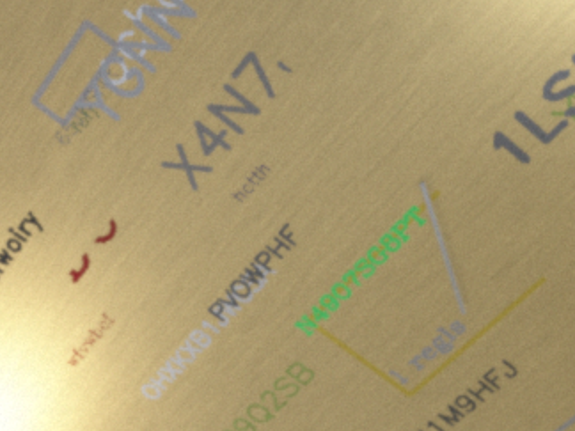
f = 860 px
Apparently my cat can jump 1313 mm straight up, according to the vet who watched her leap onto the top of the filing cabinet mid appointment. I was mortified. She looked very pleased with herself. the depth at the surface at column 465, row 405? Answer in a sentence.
The distance between the lens and the surface at column 465, row 405 is 473 mm.
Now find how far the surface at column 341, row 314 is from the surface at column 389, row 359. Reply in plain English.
Straight-line distance, the surface at column 389, row 359 to the surface at column 341, row 314: 38 mm.
